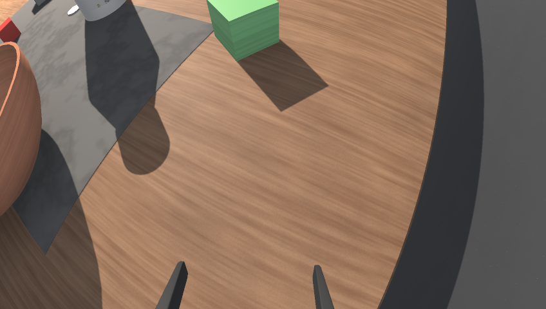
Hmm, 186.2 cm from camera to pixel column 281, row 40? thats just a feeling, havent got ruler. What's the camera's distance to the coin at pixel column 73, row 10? Around 25.7 cm.
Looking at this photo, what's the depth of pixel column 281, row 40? It's roughly 20.6 cm from the lens.
